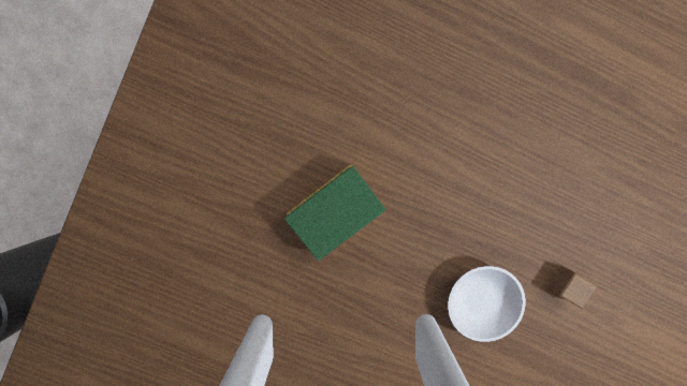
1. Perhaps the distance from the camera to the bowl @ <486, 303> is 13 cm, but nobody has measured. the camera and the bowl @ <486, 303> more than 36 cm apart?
Yes.
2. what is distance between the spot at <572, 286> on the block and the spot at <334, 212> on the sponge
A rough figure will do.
26 cm.
